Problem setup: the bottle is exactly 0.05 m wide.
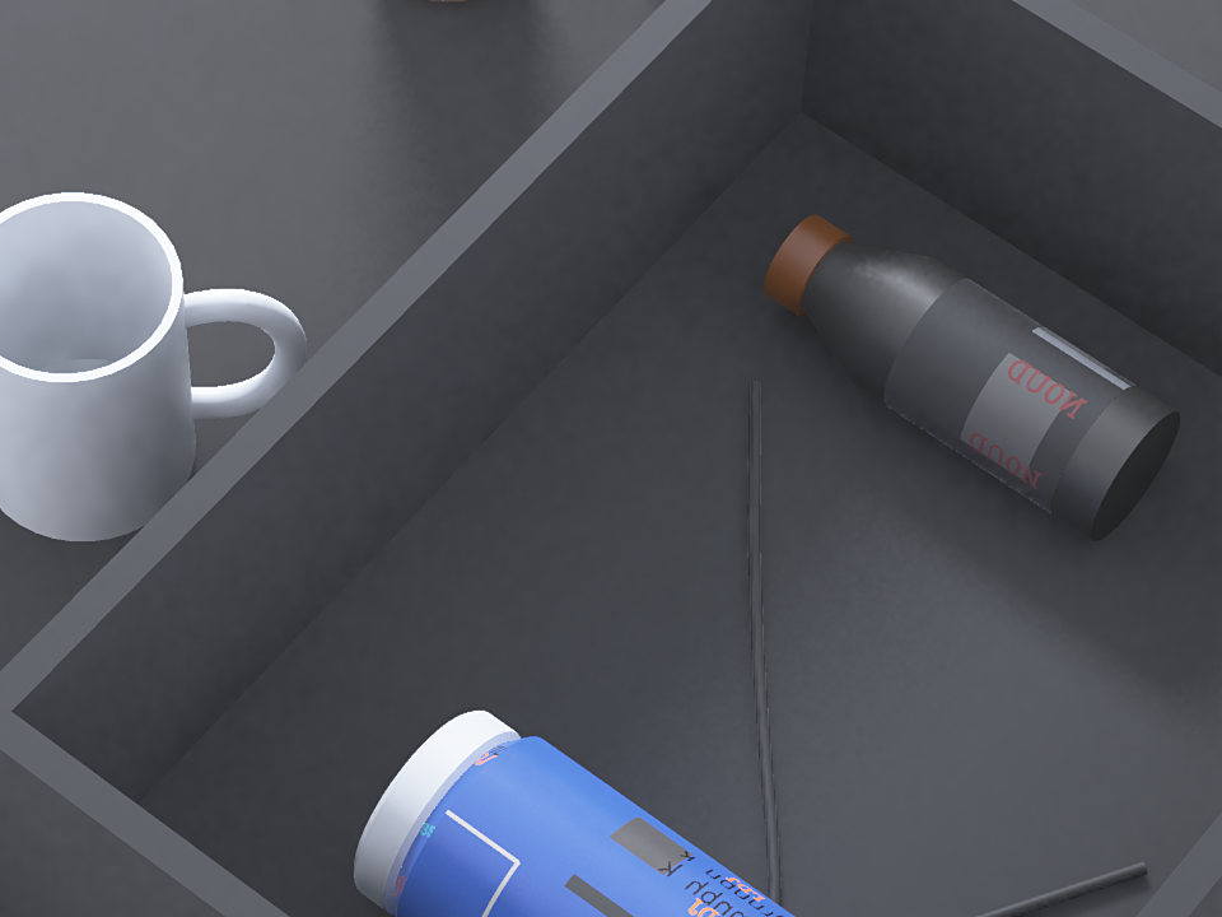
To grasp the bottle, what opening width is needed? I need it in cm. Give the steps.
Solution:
Actual size = 5.0 cm (given)
So the width is 5.0 cm.
